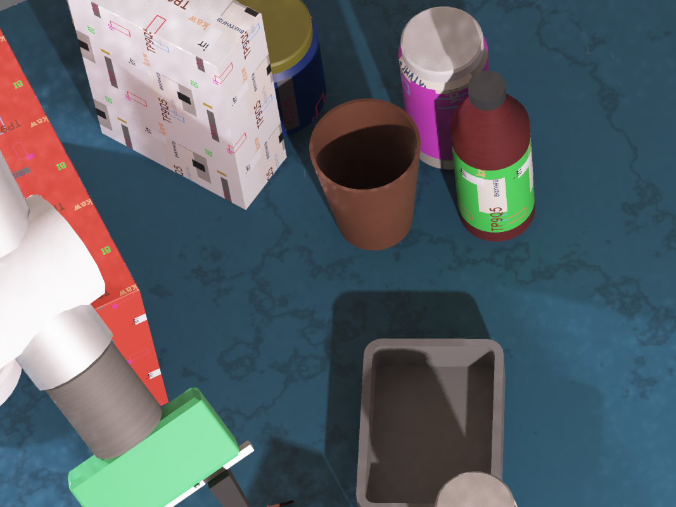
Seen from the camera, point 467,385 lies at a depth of 287cm.
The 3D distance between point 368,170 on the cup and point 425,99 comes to 10cm.
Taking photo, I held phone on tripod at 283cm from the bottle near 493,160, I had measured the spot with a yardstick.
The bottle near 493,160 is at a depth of 283cm.
